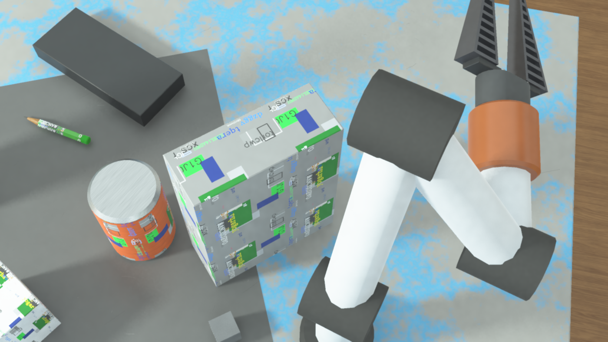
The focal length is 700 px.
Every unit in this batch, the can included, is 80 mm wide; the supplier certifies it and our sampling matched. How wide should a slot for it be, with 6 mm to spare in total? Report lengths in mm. 86 mm
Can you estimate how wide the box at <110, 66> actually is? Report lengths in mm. around 94 mm
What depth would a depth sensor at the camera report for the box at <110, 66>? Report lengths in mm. around 995 mm
